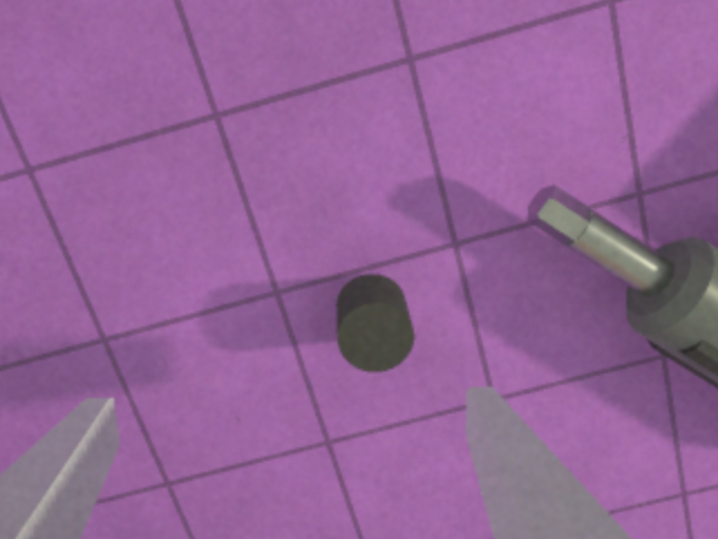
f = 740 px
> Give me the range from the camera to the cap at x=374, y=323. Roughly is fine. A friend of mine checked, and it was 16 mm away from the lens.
16 mm can't be right. It looks like about 16 cm.
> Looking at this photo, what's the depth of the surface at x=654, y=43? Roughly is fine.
15 cm
